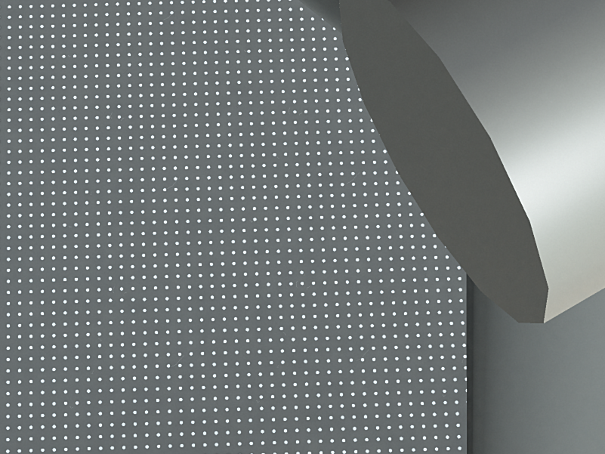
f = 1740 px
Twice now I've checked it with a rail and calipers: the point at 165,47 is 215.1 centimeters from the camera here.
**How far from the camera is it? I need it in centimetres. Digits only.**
215.1

